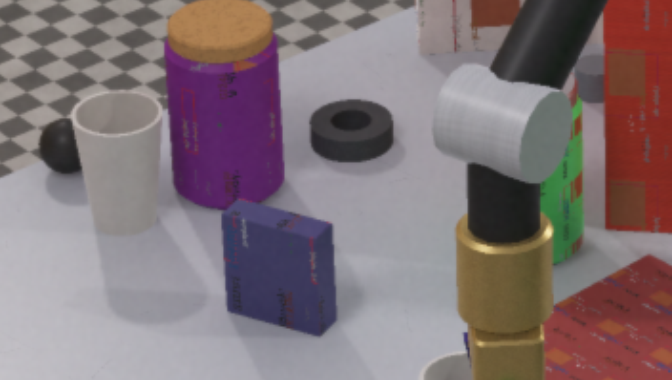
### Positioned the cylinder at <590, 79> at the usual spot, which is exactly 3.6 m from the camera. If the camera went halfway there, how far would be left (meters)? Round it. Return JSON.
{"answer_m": 1.8}

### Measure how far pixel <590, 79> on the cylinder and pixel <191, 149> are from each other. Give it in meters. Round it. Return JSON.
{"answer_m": 0.3}

